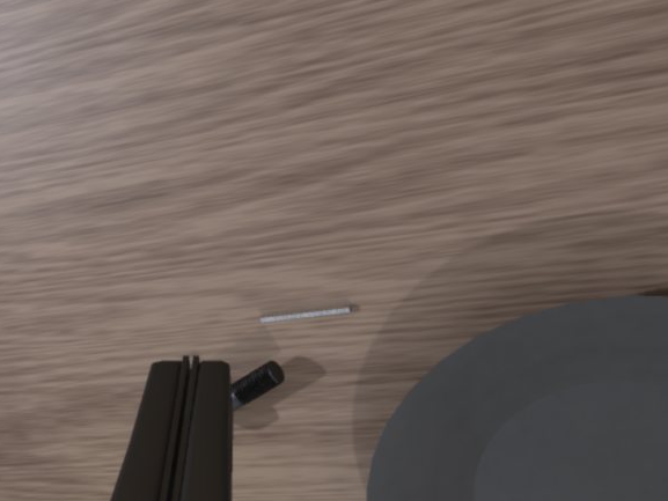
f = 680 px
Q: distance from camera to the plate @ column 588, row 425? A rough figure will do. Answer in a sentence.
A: The camera sees the plate @ column 588, row 425 at a depth of 25 cm.
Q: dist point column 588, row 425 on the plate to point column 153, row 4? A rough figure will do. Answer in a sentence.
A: Between point column 588, row 425 on the plate and point column 153, row 4, the distance is 21 cm.
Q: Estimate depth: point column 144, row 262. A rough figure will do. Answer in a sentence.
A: The camera sees point column 144, row 262 at a depth of 26 cm.
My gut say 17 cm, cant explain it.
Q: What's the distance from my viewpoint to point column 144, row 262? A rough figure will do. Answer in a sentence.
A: Seen from the camera, point column 144, row 262 lies at a depth of 26 cm.
